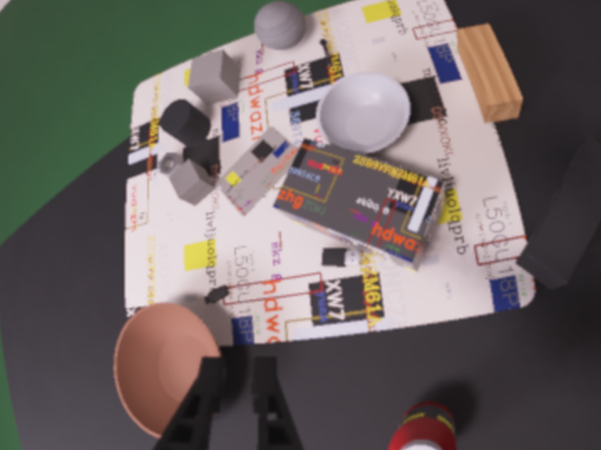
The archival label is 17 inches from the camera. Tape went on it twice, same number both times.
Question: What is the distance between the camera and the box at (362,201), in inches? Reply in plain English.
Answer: Along the camera's viewing axis, the box at (362,201) is 11.5 inches out.

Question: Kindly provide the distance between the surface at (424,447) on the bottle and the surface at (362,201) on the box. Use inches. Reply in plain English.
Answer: From the surface at (424,447) on the bottle to the surface at (362,201) on the box it is 6.9 inches.

